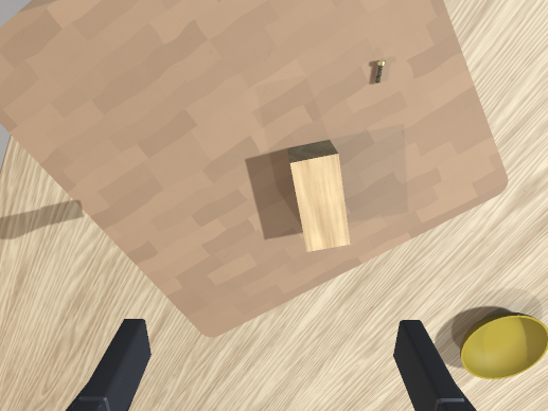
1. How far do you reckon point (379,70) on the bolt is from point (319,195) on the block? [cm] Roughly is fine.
About 13 cm
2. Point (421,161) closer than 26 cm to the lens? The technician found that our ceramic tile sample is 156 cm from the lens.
No
